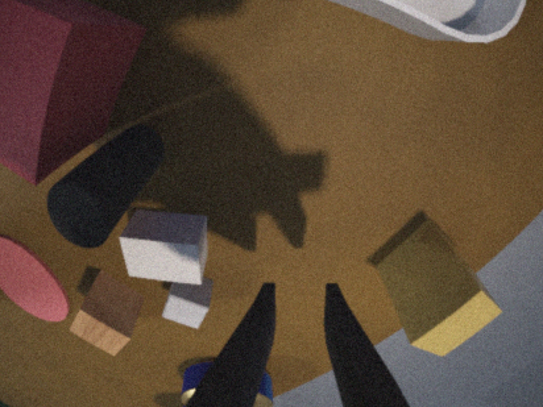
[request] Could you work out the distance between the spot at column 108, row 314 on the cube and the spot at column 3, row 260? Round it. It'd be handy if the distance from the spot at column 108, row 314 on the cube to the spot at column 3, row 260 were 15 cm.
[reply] approx. 12 cm
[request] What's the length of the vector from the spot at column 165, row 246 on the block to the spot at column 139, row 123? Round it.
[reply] approx. 6 cm
